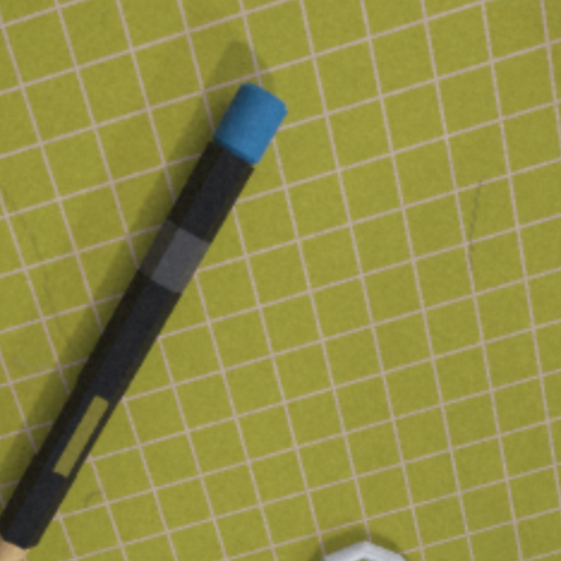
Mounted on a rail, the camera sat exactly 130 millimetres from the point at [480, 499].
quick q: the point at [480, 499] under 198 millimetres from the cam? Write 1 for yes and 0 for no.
1
